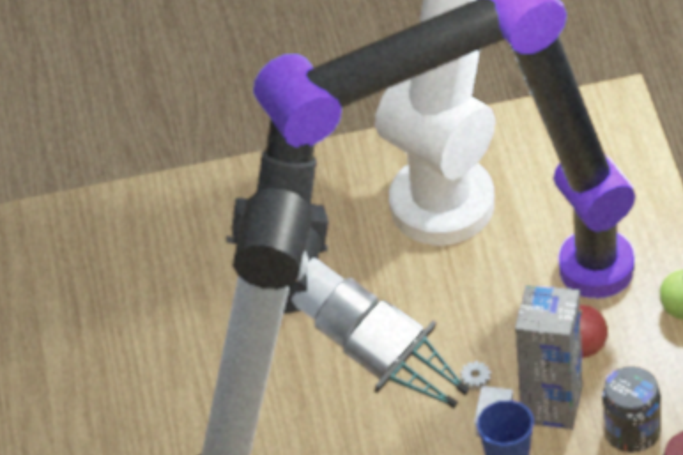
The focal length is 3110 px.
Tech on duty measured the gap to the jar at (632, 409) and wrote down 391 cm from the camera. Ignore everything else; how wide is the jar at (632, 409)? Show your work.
Distance ≈ 391.0 cm, as given
Endpoints: (602, 409), (660, 409)
Size in pixels = 660 - 602 = 58 px
True size = distance * size in pixels / focal length = 391.0 * 58 / 3110 = 7.3 cm
